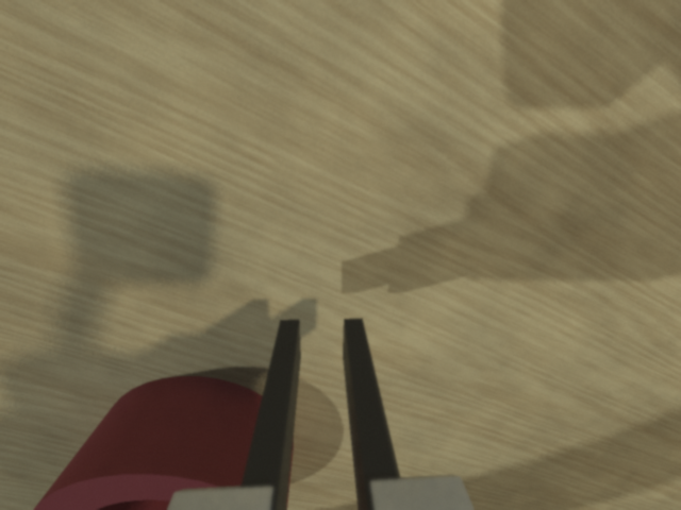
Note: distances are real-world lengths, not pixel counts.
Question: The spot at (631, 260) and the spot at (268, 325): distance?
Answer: 0.18 m

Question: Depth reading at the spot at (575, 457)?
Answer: 0.202 m

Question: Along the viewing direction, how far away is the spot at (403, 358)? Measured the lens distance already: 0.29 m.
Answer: 0.29 m

